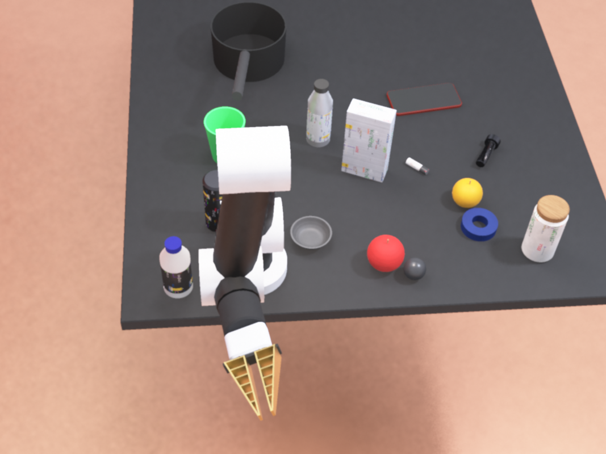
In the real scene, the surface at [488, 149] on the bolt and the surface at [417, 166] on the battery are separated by 0.16 m, point to point.
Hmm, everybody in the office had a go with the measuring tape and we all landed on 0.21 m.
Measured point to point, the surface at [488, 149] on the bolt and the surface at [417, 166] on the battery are 0.21 m apart.
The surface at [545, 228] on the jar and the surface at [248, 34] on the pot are 1.18 m apart.
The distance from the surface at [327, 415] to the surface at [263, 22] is 1.41 m.
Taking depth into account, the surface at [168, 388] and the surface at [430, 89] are 1.46 m apart.
